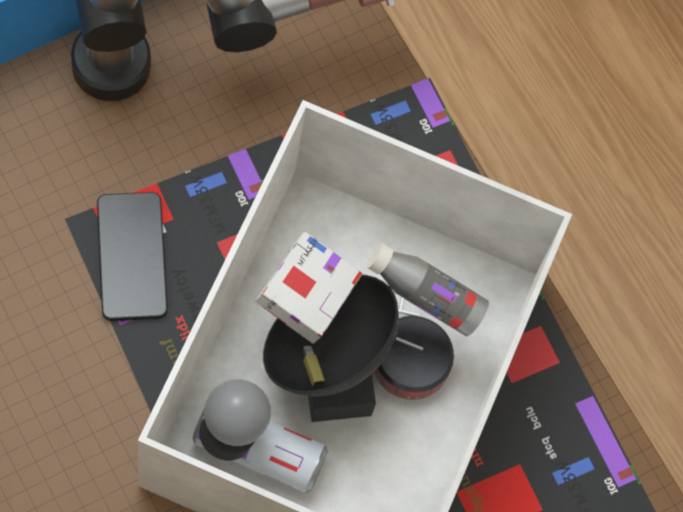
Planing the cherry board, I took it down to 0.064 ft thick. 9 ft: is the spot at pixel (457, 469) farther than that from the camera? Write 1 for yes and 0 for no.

0

